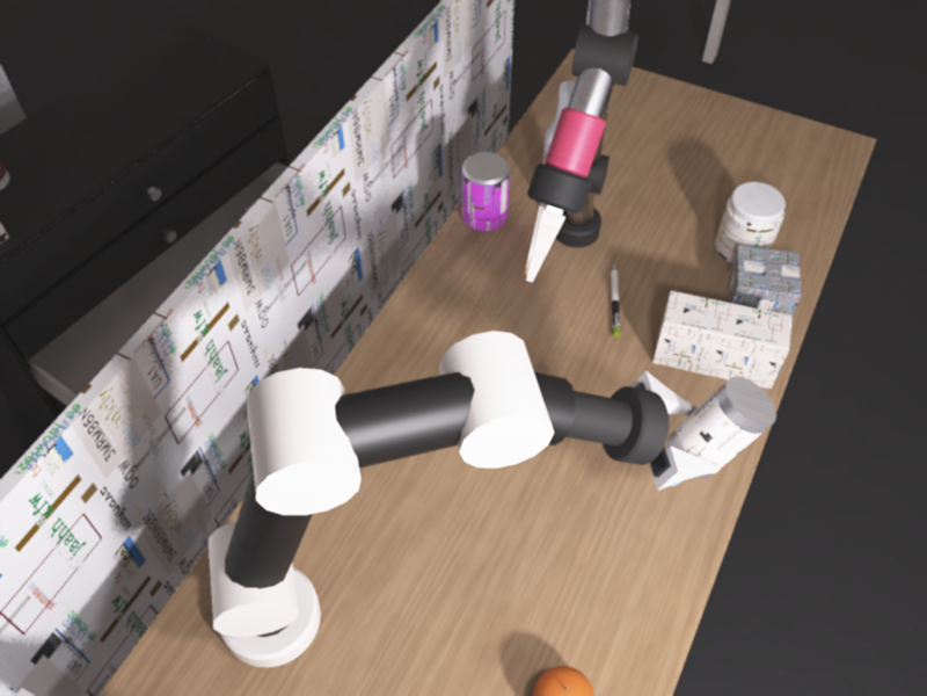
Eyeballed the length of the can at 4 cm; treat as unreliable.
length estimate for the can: 12 cm
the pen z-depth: 139 cm
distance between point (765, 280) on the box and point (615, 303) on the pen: 22 cm
